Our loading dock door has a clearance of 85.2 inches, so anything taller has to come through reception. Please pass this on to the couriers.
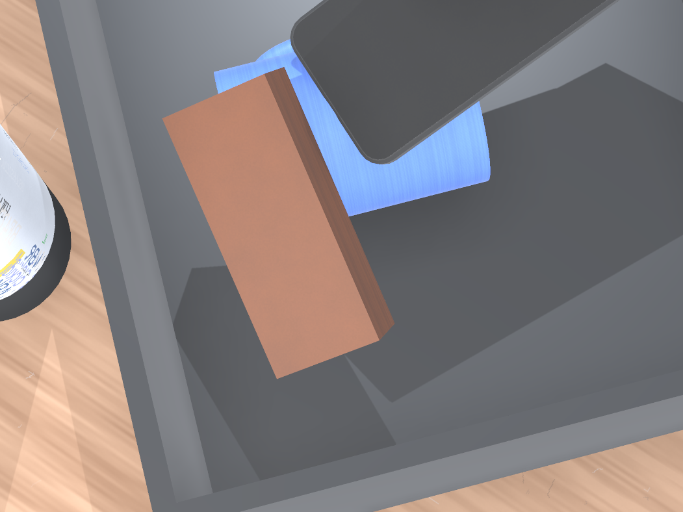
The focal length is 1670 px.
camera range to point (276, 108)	27.1 inches
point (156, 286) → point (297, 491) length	7 inches
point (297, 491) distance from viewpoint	24.1 inches
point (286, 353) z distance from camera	27.9 inches
